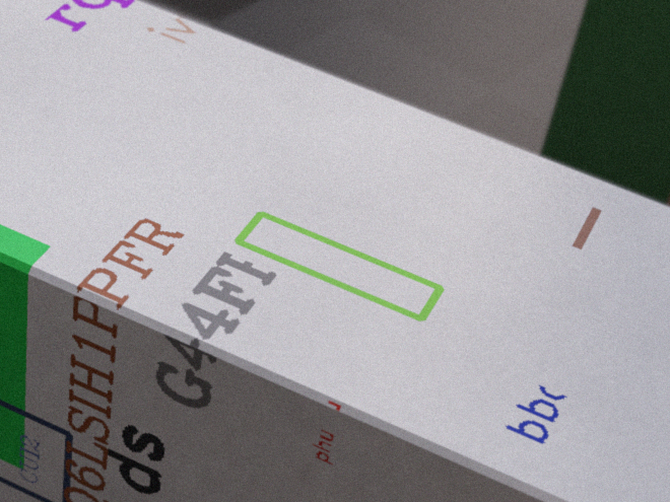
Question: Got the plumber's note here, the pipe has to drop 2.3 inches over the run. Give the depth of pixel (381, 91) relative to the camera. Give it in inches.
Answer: 15.2 inches

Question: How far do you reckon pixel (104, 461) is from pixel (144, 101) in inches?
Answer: 2 inches

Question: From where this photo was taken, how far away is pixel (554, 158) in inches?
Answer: 14.6 inches

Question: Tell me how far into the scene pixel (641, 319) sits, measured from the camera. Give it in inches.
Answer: 7.7 inches

